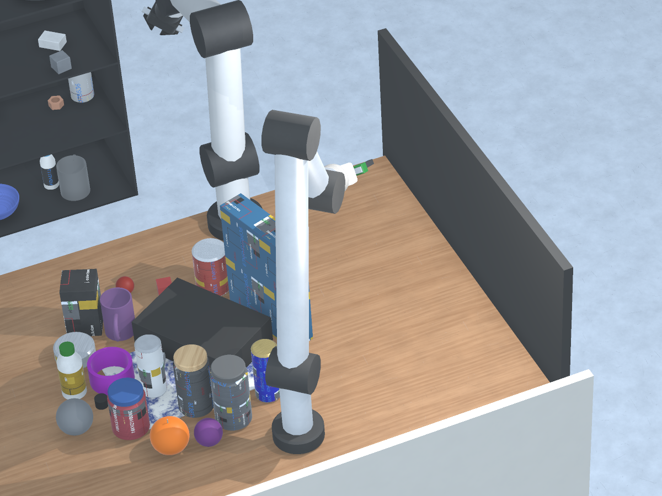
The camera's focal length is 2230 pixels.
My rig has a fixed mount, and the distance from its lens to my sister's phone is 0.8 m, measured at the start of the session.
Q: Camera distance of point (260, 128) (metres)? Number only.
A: 6.6
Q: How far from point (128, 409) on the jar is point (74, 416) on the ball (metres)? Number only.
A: 0.1
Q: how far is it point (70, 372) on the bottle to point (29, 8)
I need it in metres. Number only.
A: 1.7
